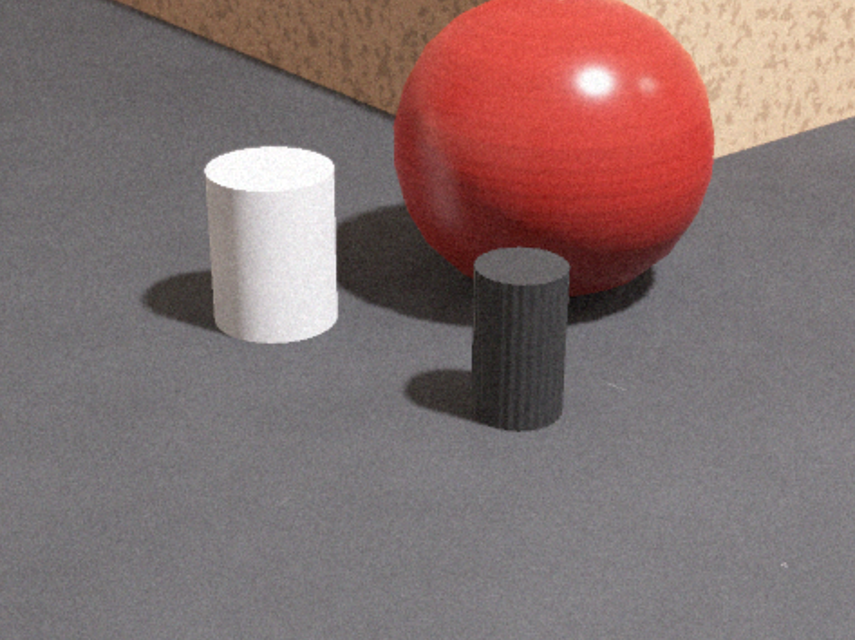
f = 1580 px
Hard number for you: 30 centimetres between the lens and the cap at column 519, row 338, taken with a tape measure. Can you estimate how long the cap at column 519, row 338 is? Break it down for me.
Distance from the camera = 30.0 cm (from the question)
Opposite edges: (516, 431), (522, 248)
Size in the image = √((522 - 516)² + (431 - 248)²) = 183 px
True size = distance from the camera · size in the image / focal length = 30.0 · 183 / 1580 = 3.5 cm
